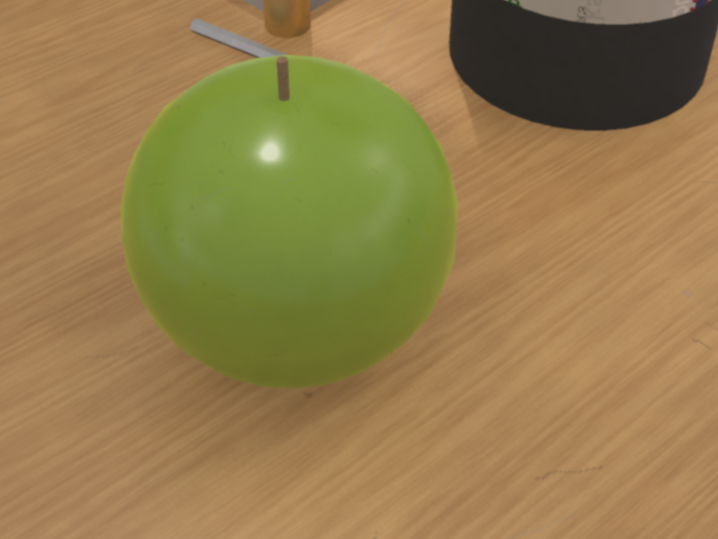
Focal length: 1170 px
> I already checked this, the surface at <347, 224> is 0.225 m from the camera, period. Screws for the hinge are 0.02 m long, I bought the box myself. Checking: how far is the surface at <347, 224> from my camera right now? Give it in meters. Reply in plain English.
0.225 m.
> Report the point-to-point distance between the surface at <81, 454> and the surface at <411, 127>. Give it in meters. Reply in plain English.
Straight line: 0.101 m.
